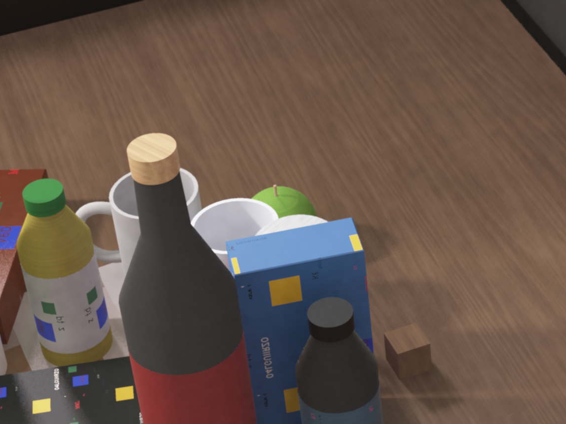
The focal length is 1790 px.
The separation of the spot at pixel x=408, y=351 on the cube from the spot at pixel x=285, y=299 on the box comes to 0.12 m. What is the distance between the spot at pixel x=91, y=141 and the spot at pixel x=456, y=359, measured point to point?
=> Straight line: 0.35 m.
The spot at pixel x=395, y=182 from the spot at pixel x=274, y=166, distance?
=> It comes to 0.09 m.
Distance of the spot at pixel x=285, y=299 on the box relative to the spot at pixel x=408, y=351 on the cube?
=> It comes to 0.12 m.
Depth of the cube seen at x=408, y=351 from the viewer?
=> The camera is 1.02 m from the cube seen at x=408, y=351.
